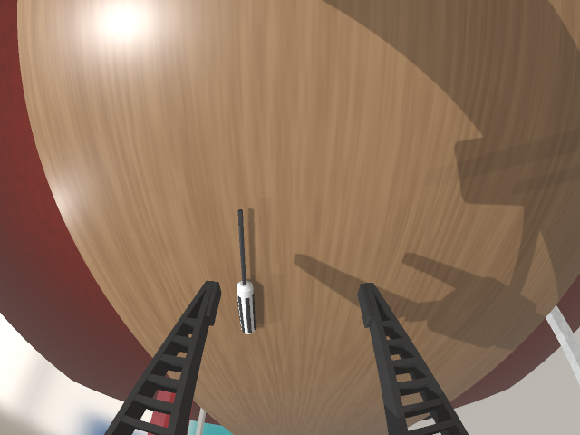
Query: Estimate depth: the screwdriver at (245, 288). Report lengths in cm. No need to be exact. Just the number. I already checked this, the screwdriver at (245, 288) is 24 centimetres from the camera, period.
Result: 24
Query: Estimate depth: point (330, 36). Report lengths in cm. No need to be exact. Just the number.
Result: 13
